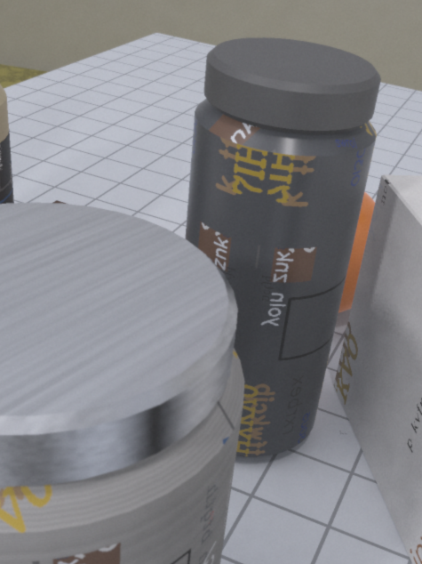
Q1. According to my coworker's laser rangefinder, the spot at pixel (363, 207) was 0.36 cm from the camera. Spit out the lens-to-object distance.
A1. About 0.36 m, going by the photo. Is 0.36 cm a typo?

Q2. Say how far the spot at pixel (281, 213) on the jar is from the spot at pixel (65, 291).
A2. My estimate is 0.106 m.

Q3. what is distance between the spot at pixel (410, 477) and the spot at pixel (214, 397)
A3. roughly 0.148 m

